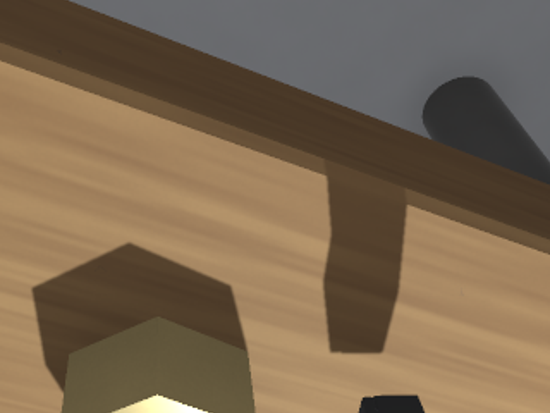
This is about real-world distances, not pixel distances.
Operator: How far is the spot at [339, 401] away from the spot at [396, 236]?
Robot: 4.9 centimeters
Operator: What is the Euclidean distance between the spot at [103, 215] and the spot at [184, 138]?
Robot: 2.2 centimeters
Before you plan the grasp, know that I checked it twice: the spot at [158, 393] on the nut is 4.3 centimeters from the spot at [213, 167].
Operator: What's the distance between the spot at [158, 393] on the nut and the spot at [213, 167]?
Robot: 4.3 centimeters
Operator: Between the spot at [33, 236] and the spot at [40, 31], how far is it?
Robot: 3.8 centimeters
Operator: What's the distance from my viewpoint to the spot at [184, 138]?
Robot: 12.1 centimeters
